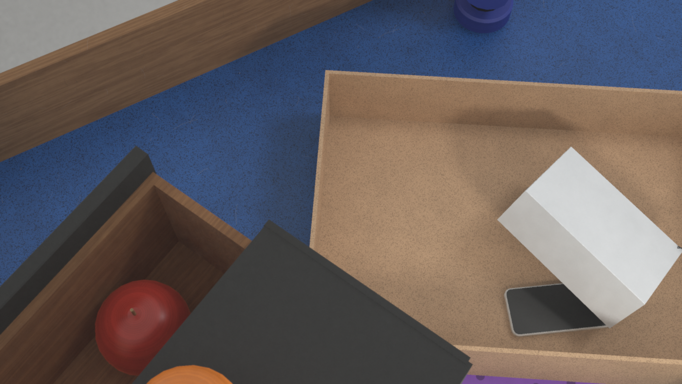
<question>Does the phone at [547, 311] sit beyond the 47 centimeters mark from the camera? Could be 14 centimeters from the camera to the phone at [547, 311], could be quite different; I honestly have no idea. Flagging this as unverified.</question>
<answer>Yes</answer>
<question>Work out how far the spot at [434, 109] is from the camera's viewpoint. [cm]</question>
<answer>125.5</answer>
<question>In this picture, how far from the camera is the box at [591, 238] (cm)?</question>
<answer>106.9</answer>
